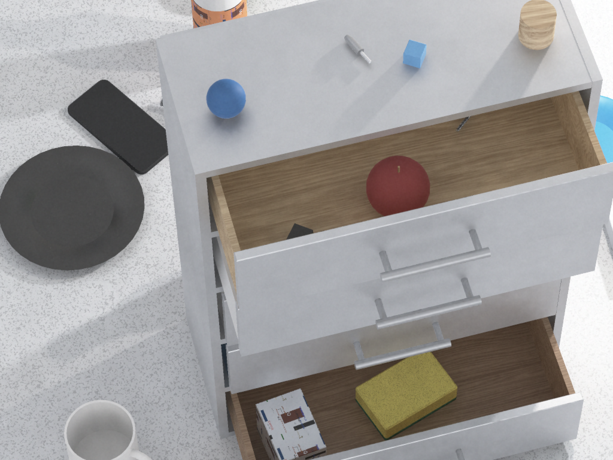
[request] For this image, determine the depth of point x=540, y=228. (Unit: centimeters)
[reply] Around 270 centimetres.
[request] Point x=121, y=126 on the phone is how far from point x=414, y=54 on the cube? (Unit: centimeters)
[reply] Around 83 centimetres.
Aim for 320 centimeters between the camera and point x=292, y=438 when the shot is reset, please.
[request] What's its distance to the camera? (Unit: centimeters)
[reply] Around 308 centimetres.
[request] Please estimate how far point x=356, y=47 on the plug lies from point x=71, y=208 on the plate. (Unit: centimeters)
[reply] Around 78 centimetres.
